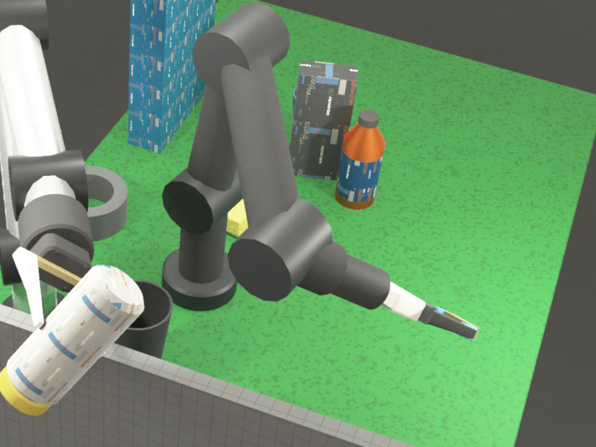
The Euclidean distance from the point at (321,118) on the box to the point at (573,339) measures 122.2 centimeters.
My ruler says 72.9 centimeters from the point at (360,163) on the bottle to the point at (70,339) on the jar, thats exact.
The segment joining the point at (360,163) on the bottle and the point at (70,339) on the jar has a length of 72.9 centimeters.
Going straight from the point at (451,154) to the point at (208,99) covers 61.3 centimeters.
